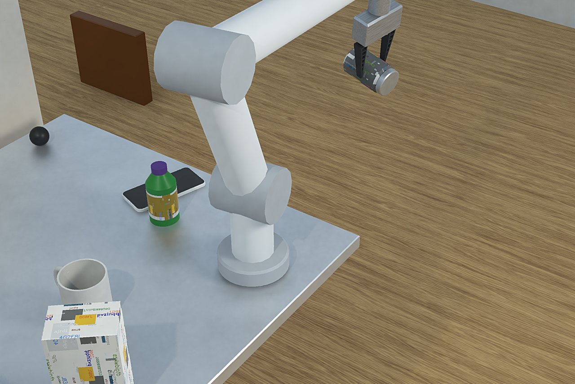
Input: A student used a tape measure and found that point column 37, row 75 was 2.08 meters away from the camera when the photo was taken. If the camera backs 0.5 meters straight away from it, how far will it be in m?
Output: 2.58
